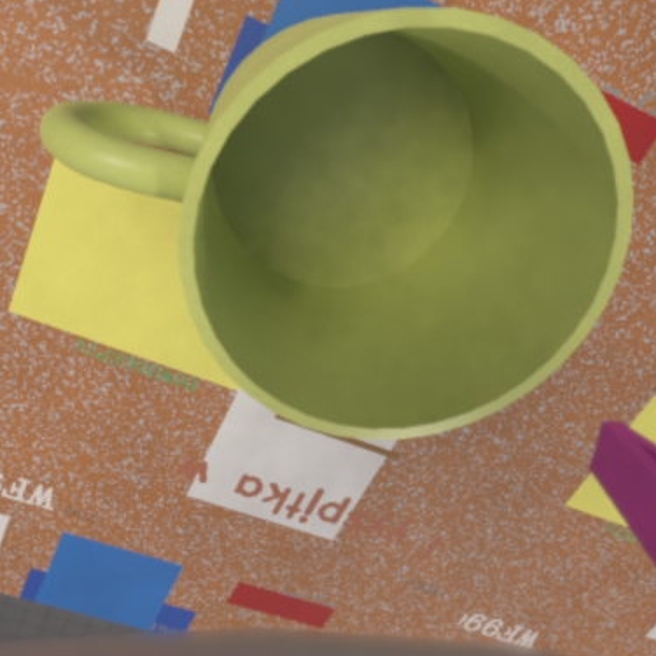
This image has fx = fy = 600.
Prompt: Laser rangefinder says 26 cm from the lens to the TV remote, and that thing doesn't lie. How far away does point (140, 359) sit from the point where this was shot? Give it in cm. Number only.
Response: 21.8

